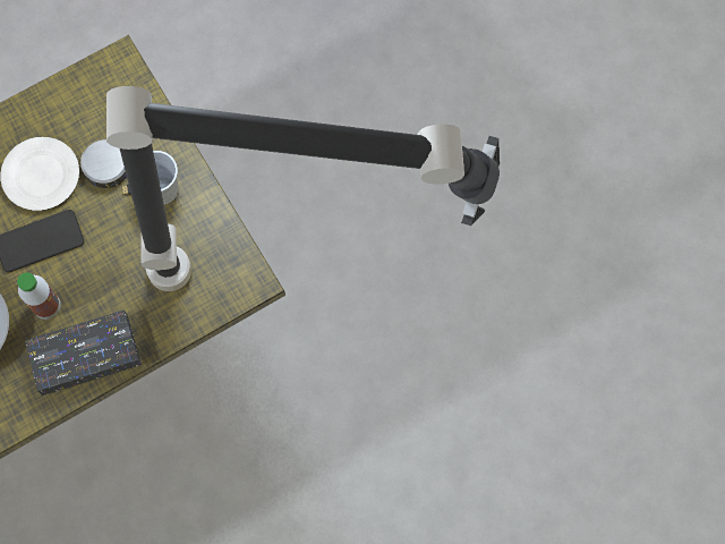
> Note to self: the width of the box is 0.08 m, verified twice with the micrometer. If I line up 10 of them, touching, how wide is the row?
It works out to 0.8 m.
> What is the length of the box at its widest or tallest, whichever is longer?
0.14 m.
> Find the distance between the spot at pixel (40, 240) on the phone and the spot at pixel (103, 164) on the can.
0.14 m
